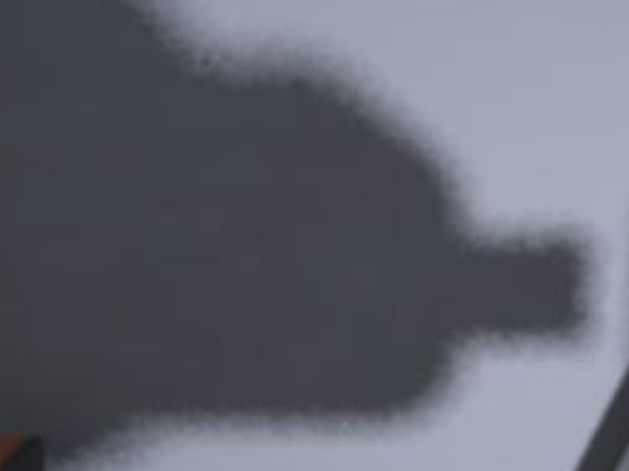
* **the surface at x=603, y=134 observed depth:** 12.2 cm
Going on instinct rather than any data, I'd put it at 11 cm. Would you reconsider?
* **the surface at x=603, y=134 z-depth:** 12.2 cm
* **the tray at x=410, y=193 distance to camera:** 12.7 cm
